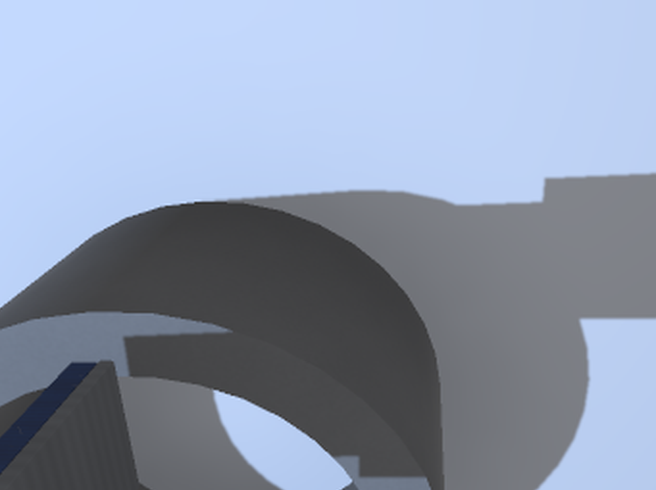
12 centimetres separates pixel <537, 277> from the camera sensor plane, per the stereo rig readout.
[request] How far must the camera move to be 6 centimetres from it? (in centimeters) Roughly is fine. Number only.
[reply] 6
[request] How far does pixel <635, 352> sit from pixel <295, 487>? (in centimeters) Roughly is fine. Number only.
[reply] 8
